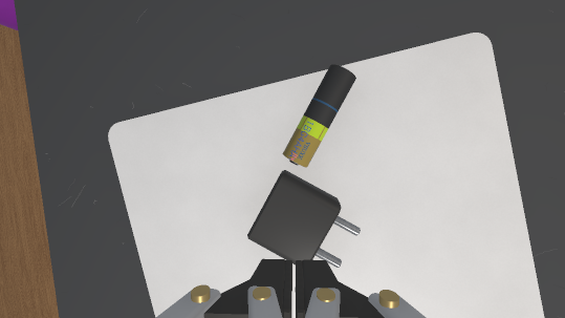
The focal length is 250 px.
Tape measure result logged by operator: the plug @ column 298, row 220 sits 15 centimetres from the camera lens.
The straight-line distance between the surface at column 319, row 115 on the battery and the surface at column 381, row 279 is 12 centimetres.
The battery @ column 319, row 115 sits 15 centimetres from the camera.
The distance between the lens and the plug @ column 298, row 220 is 15 centimetres.
